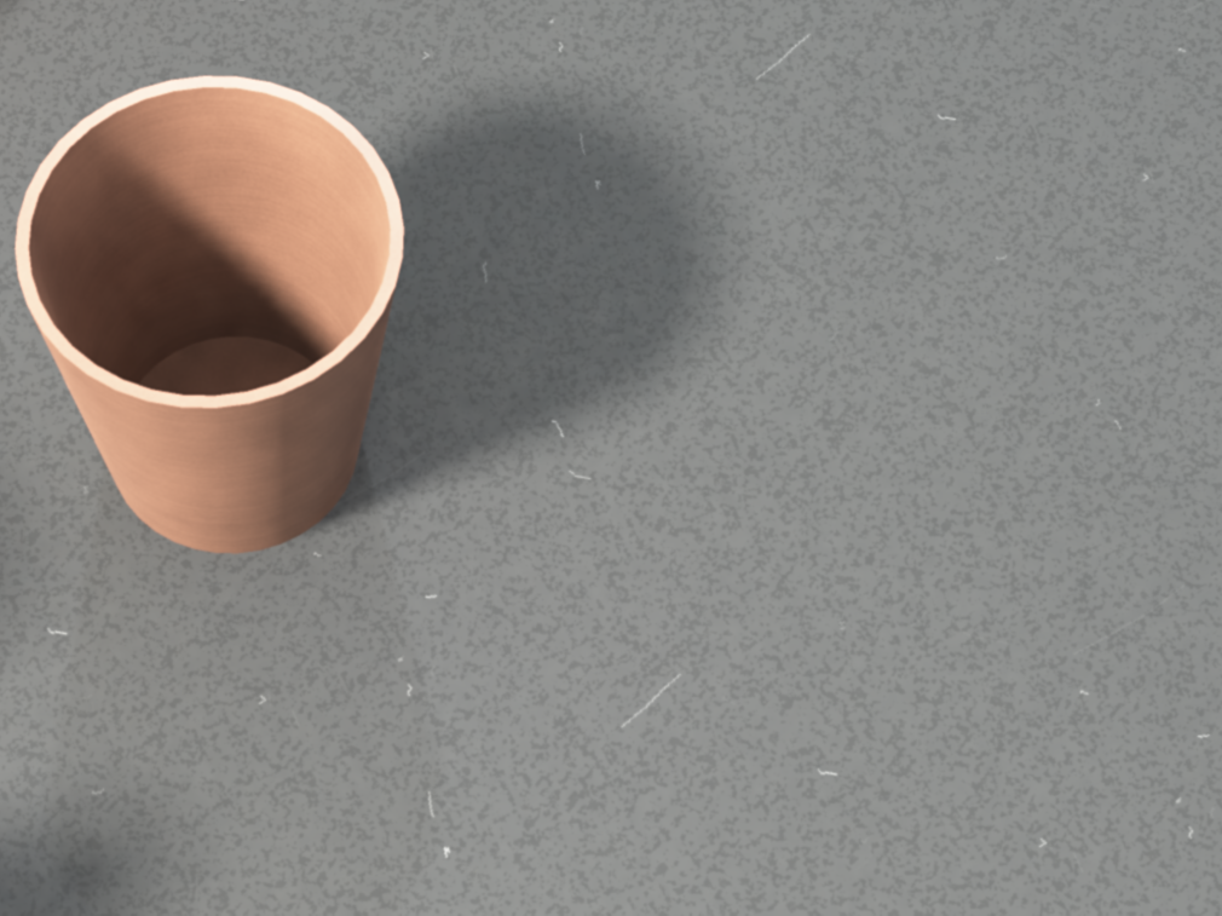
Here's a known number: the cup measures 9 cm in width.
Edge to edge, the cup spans 9 cm.
